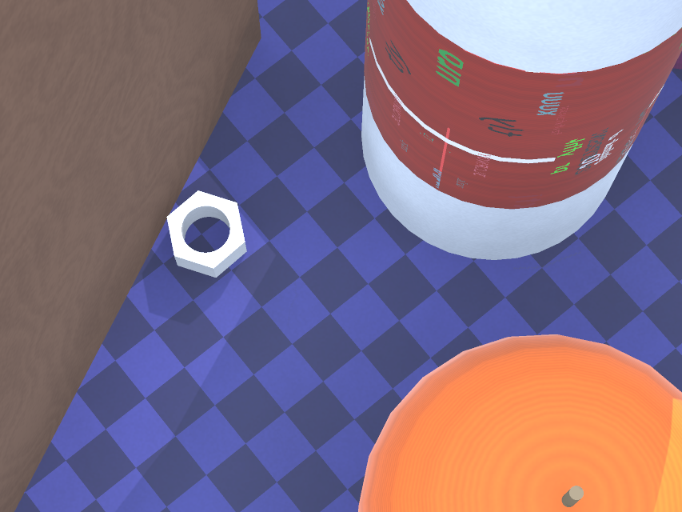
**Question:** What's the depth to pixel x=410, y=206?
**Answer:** 37 cm

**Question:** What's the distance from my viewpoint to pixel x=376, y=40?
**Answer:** 31.4 cm

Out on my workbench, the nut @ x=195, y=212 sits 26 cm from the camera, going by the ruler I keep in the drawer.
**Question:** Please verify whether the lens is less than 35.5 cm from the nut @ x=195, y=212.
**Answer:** yes

